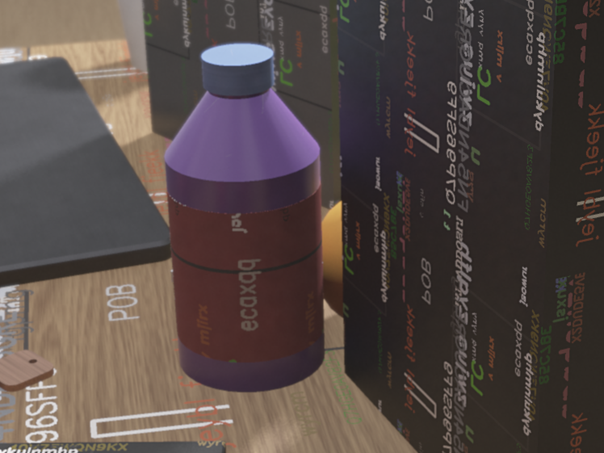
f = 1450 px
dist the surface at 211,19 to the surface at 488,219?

About 393 millimeters

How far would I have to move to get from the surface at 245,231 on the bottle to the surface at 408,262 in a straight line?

About 78 millimeters

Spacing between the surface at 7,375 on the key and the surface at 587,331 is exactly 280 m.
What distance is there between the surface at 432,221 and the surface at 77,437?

About 182 millimeters

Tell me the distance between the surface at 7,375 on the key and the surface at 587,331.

280 m can't be right. It looks like about 282 millimeters.

